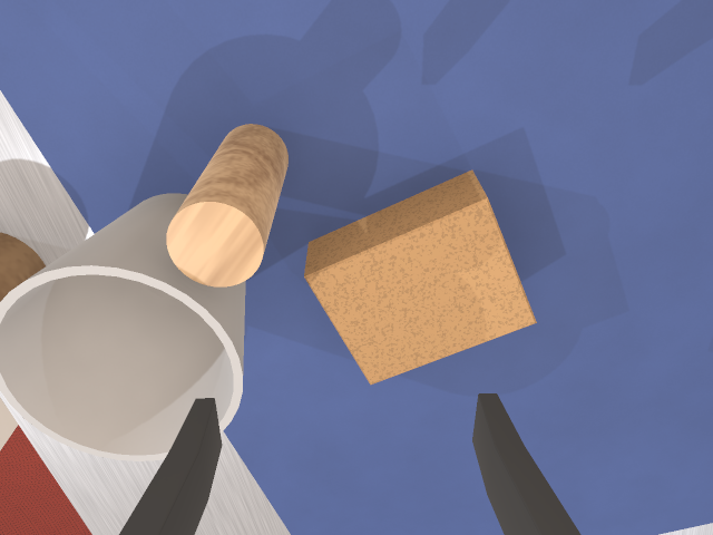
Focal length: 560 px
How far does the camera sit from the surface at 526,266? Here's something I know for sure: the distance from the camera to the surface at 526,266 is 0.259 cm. 0.259 cm can't be right. It looks like about 0.259 meters.
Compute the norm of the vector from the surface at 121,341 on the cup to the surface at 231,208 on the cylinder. 0.108 meters
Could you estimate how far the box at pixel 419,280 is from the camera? 0.225 meters
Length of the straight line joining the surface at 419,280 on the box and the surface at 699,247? 0.134 meters
